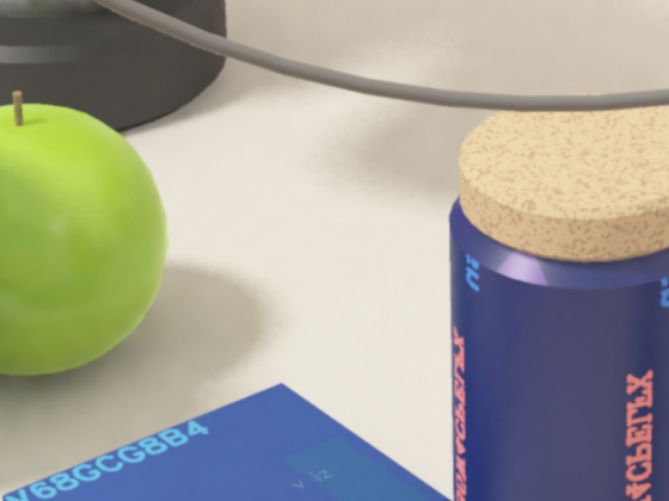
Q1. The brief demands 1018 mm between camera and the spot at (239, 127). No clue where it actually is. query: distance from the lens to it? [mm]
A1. 1327 mm

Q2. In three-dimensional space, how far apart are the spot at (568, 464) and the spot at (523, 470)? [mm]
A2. 12 mm

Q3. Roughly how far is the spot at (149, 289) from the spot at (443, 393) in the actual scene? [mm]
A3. 91 mm

